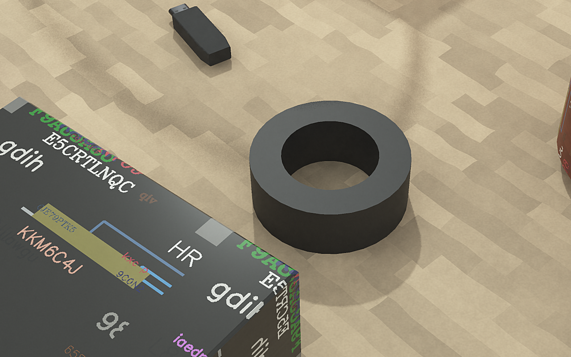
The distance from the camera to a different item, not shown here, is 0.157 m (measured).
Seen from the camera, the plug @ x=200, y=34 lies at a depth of 0.382 m.
